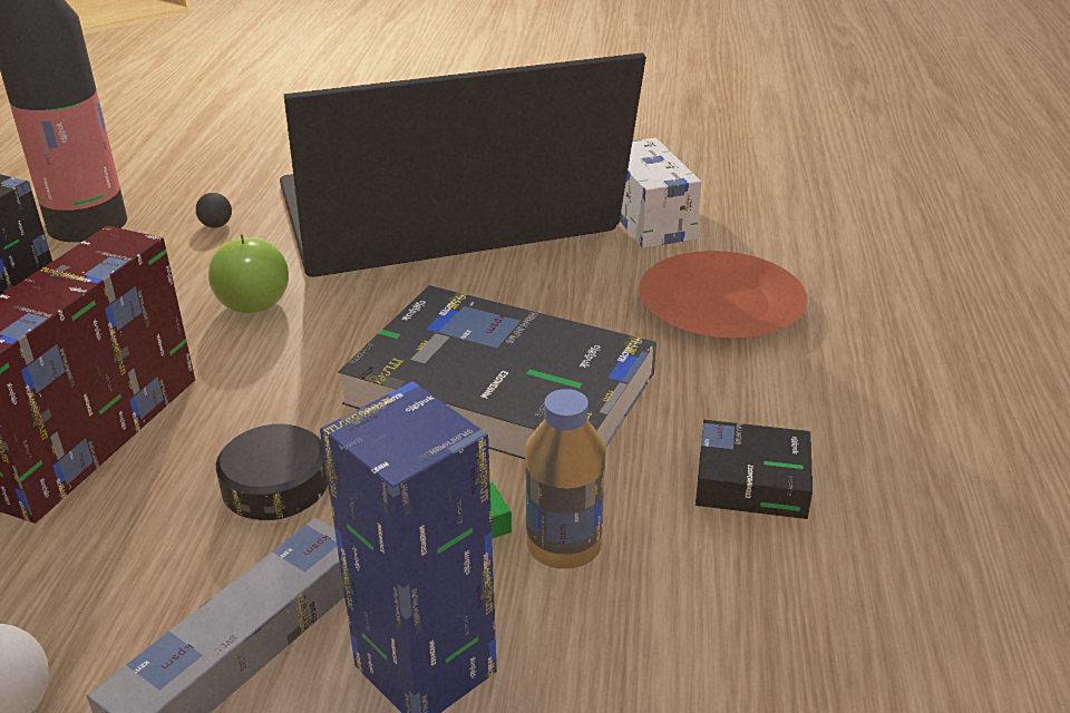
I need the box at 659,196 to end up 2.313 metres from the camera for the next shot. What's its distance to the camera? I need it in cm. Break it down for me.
Actual size ~ 8.2 cm
Endpoints: (625, 191), (699, 197)
Size in pixels = sqrt((699 - 625)**2 + (197 - 191)**2) = 74 px
Focal length ~ 1100 px
Depth = focal length * actual size / size in pixels = 1100 * 8.2 / 74 = 121.9 cm
